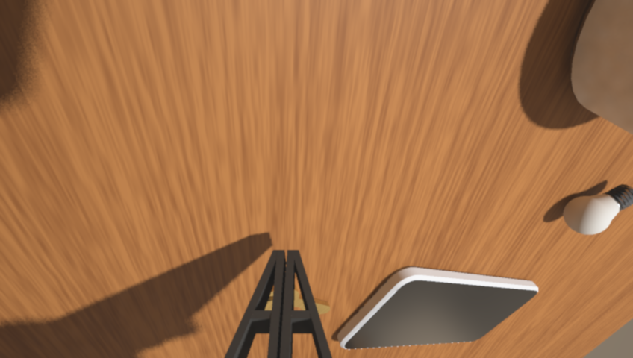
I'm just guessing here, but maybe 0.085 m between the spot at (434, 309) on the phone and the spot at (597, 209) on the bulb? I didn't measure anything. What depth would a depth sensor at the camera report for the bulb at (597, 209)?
Roughly 0.182 m
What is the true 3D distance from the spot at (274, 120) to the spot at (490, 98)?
Roughly 0.079 m
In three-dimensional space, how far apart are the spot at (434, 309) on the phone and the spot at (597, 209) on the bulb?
Roughly 0.102 m
